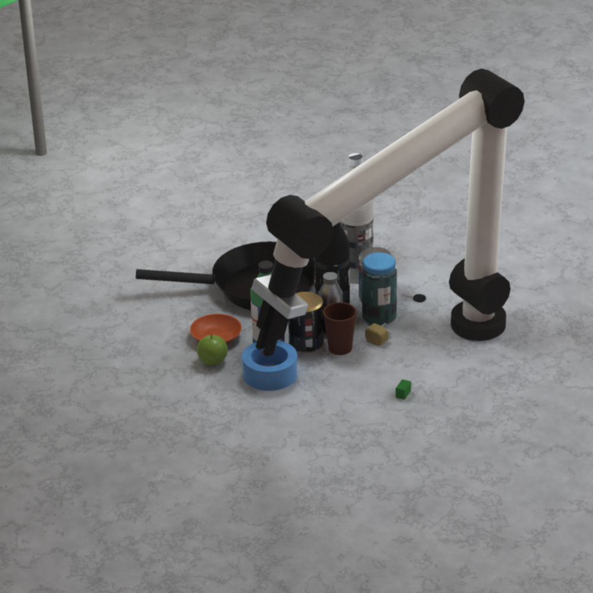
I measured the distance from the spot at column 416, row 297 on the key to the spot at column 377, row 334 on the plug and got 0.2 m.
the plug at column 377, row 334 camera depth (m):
4
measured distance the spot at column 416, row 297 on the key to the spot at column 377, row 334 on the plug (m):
0.2
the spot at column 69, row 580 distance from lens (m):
3.43
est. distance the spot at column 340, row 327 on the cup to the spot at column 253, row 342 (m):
0.19
